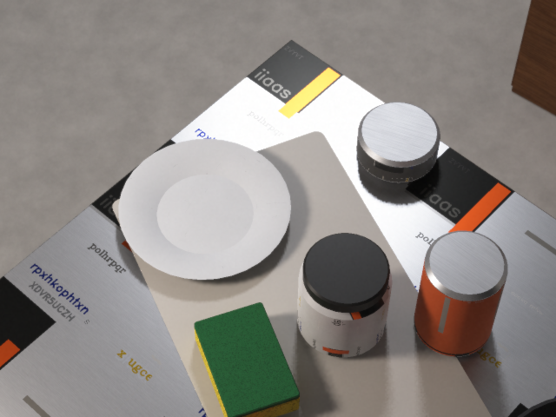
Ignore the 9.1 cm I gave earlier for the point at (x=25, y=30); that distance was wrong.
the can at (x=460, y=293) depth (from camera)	113.7 cm
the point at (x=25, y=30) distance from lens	266.6 cm
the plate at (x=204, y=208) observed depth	131.5 cm
